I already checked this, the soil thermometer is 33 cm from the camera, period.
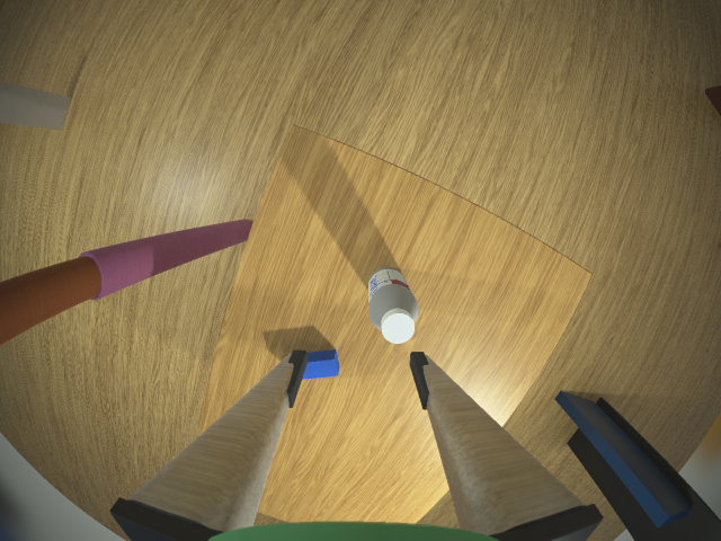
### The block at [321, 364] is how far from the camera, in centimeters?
Measured from the camera, the block at [321, 364] is 41.8 cm away.

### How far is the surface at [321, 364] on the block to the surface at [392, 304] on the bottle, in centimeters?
The straight-line distance between the surface at [321, 364] on the block and the surface at [392, 304] on the bottle is 17.8 cm.

